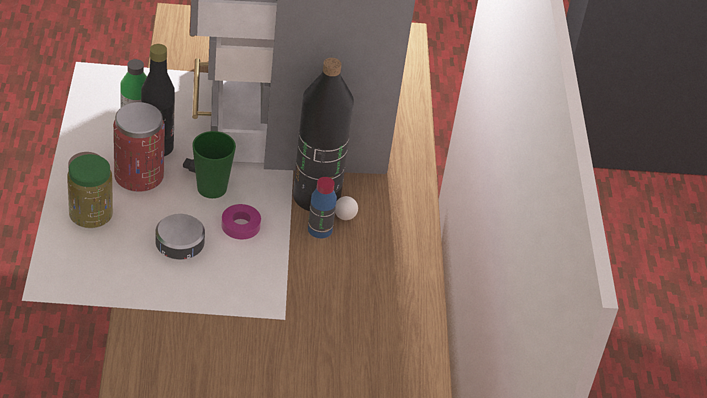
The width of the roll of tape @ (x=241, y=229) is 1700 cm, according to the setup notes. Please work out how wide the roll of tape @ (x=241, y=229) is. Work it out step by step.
1700 cm can't be right, so I'll go by the picture.
Distance from the camera ≈ 257.4 cm
Opposite edges: (221, 221), (260, 221)
Size in the image = 260 - 221 = 39 px
Focal length ≈ 1460 px
True size = distance from the camera × size in the image / focal length = 257.4 × 39 / 1460 = 6.9 cm
